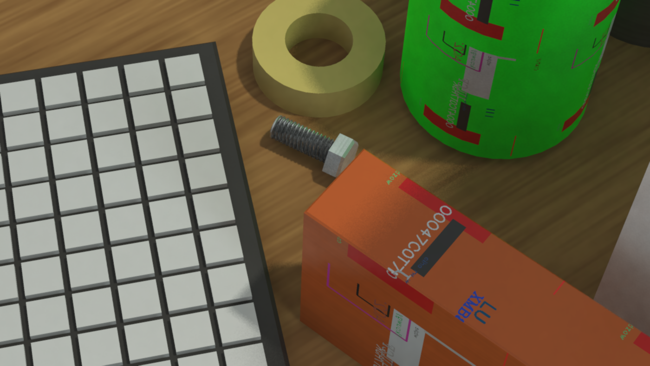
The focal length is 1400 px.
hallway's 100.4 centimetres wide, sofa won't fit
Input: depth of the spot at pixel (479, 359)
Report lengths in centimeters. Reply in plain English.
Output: Around 51.2 centimetres.
